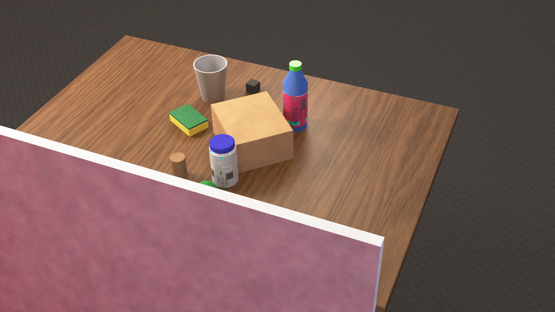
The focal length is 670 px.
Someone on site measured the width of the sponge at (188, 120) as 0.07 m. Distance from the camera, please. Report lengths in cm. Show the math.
True size = 7.0 cm (your figure)
Endpoints: (180, 129), (196, 110)
Size in the image = sqrt((196 - 180)**2 + (129 - 110)**2) = 25 px
Depth = focal length * true size / size in the image = 670 * 7.0 / 25 = 187.6 cm
